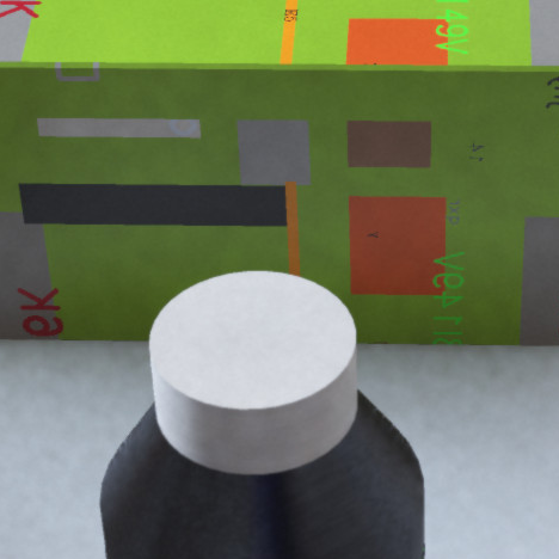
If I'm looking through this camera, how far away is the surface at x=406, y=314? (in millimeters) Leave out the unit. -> 477
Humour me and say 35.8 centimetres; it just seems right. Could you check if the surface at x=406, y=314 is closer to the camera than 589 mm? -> Yes.
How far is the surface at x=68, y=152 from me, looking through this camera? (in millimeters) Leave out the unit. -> 455
